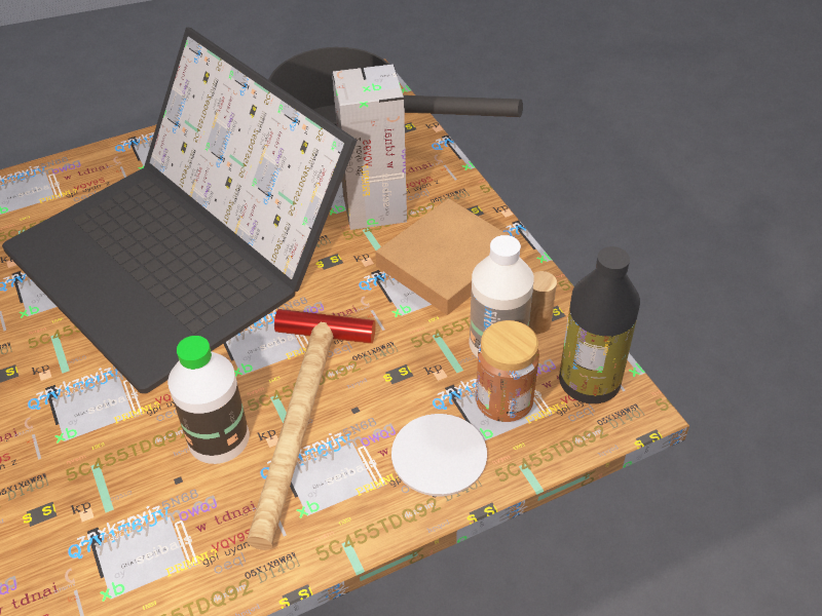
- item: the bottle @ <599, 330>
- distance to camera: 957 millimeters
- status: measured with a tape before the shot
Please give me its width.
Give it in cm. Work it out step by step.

Depth = 95.7 cm, as given
Edges: (568, 317), (633, 332)
Apparent size = sqrt((633 - 568)^2 + (332 - 317)^2) = 67 px
Focal length ≈ 970 px
Real size = depth * apparent size / focal length = 95.7 * 67 / 970 = 6.6 cm
